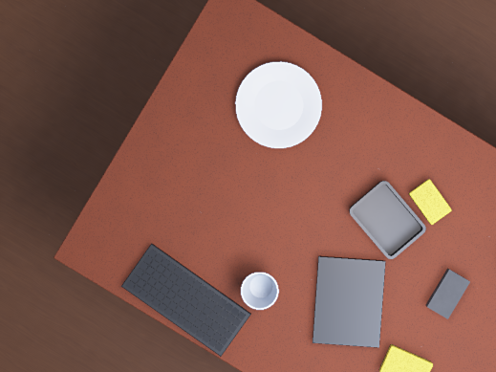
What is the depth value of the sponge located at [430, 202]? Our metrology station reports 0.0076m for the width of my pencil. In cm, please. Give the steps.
Actual span ≈ 6.0 cm
Edge pixels: (420, 208), (440, 194)
Span in pixels = √((440 − 420)² + (208 − 194)²) = 24 px
Focal length ≈ 1220 px
Depth = focal length × actual span / span in pixels = 1220 × 6.0 / 24 = 305.0 cm
